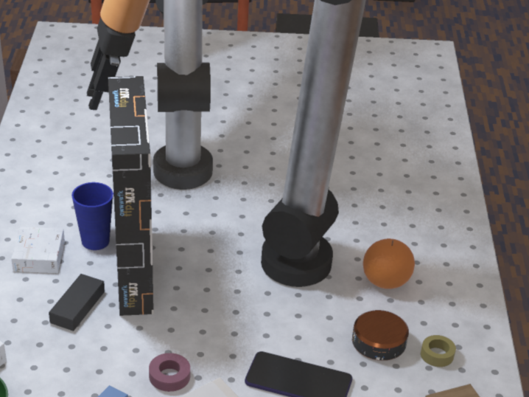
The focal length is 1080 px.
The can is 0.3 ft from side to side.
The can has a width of 0.3 ft.
